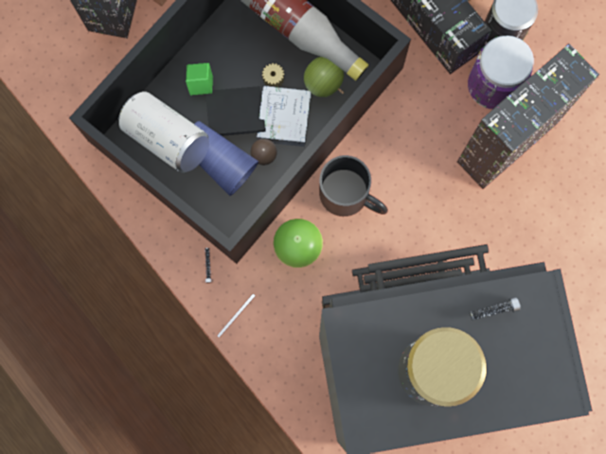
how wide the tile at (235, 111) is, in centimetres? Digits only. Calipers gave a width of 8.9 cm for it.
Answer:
8.9
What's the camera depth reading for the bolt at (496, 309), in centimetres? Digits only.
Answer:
113.9
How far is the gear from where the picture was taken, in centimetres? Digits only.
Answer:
167.1
